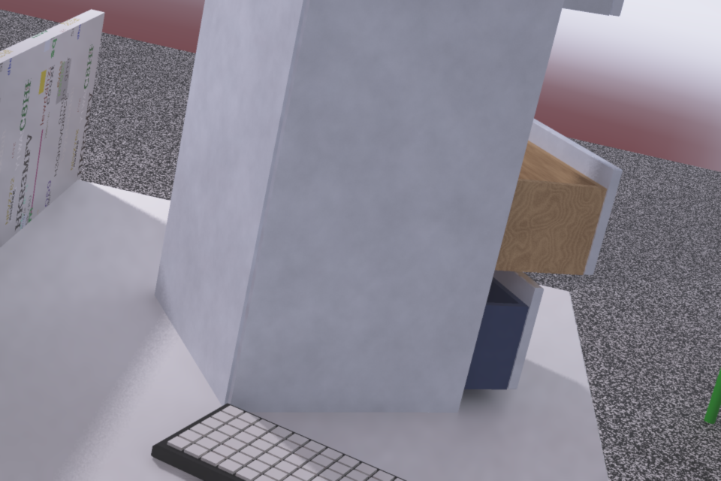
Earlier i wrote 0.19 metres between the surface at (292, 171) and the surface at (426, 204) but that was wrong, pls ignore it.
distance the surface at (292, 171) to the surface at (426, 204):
0.15 metres
